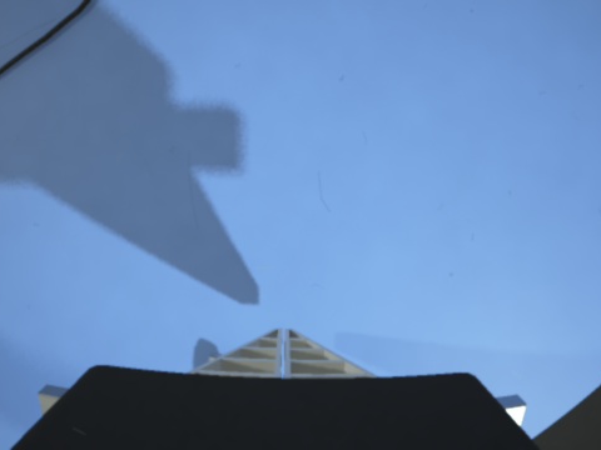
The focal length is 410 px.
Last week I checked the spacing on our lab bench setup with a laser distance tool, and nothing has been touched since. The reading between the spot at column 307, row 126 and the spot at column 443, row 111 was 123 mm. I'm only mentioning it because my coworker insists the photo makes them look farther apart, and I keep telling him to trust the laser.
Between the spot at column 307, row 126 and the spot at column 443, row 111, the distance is 123 mm.
